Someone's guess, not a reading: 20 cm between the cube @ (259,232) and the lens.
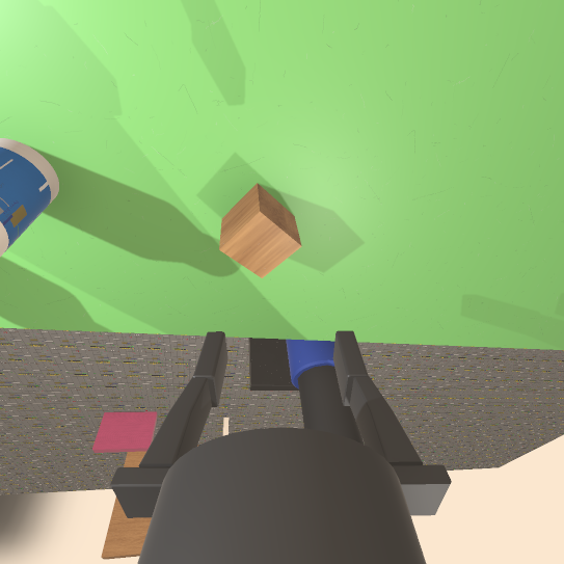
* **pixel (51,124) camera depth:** 22 cm.
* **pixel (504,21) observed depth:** 20 cm.
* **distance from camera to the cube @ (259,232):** 24 cm.
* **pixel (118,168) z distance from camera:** 24 cm.
